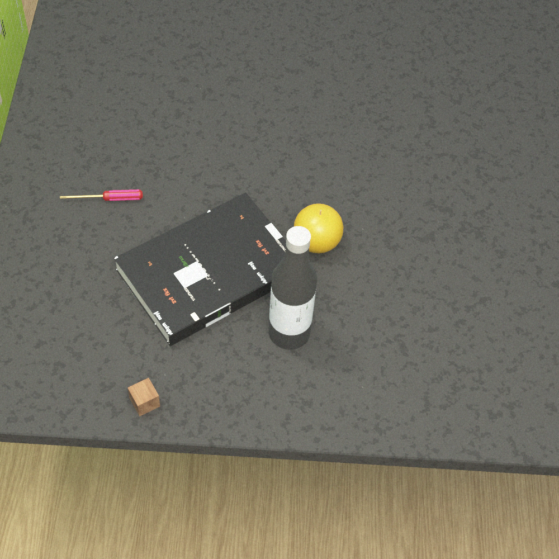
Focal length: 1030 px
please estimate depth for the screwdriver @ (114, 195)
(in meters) The screwdriver @ (114, 195) sits about 1.58 m away.
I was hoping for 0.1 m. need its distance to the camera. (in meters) About 1.58 m from the camera.
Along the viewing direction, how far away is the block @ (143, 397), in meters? It's about 1.37 m away.
